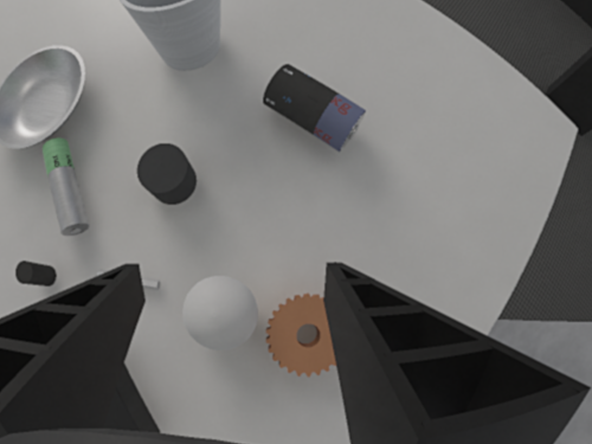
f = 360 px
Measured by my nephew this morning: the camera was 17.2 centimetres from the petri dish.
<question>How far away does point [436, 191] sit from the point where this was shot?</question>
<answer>24.4 centimetres</answer>
